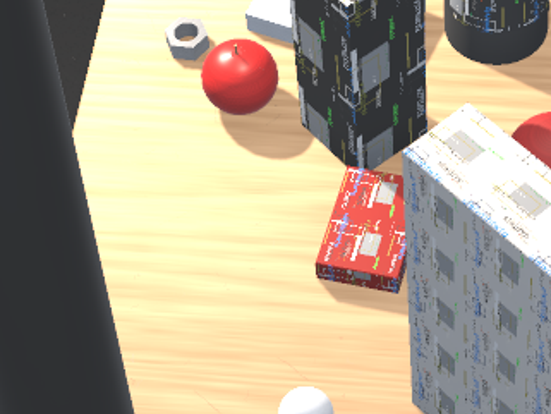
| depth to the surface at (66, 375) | 111.8 cm |
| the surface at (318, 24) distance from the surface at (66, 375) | 47.1 cm |
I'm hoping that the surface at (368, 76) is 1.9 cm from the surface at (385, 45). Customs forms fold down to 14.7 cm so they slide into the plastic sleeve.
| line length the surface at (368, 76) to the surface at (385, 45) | 2.8 cm |
